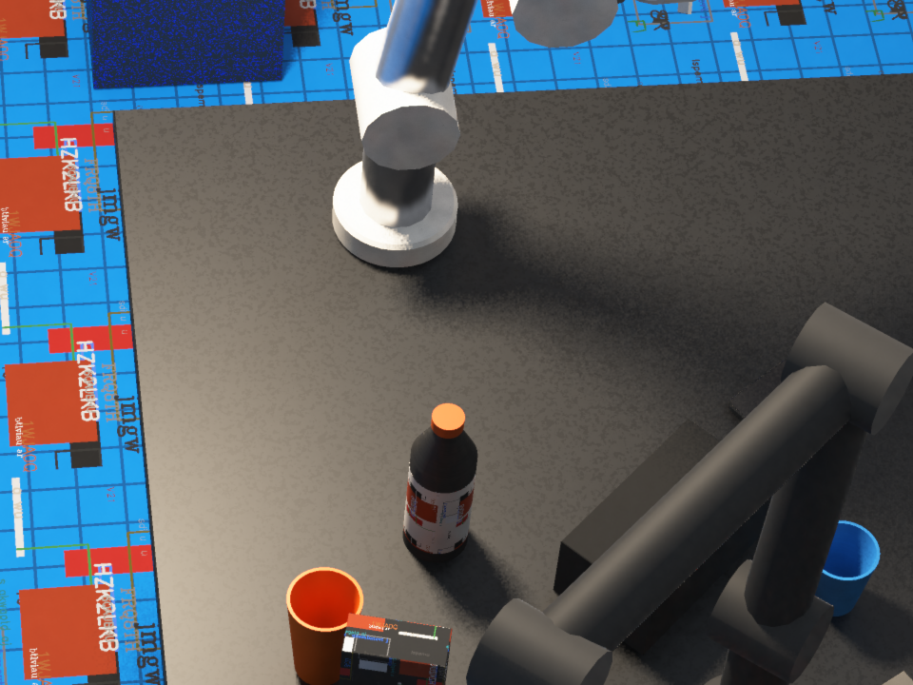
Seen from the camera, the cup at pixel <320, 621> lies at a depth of 10.6 ft.
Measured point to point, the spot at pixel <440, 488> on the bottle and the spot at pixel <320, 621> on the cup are 0.5 ft apart.
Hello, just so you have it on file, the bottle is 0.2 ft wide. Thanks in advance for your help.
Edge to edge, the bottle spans 0.2 ft.
